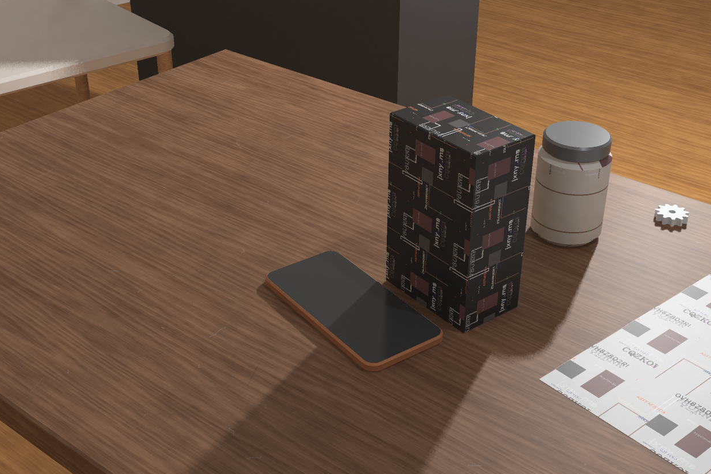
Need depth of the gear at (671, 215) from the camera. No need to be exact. 96 cm
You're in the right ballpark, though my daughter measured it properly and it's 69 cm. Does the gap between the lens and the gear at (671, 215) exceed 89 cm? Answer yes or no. No
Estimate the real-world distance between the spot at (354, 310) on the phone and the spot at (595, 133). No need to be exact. 20 cm
